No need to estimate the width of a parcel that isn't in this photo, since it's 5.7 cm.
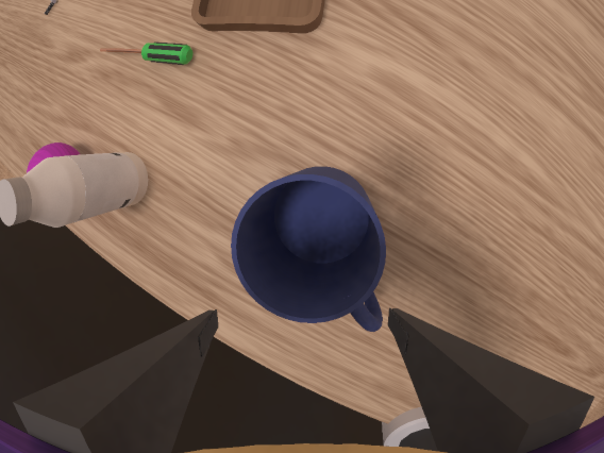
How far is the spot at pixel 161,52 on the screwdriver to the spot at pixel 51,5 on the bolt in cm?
22.3 cm
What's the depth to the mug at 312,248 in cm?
25.6 cm
